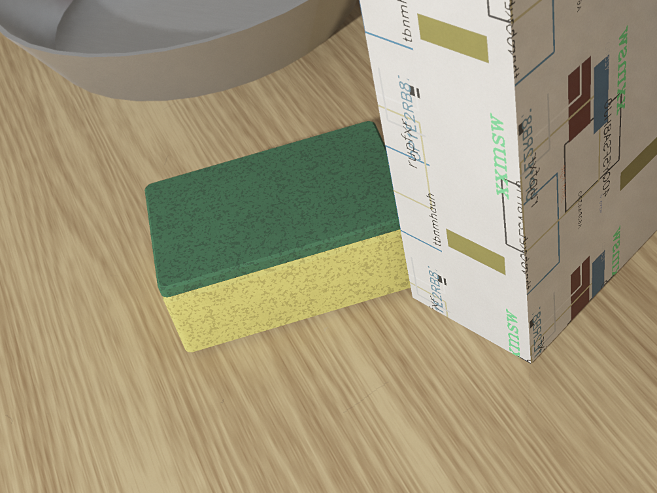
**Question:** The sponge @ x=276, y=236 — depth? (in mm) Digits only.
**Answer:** 372

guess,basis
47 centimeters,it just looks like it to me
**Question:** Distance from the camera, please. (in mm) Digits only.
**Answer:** 372

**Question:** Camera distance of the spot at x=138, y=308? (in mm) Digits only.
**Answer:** 414

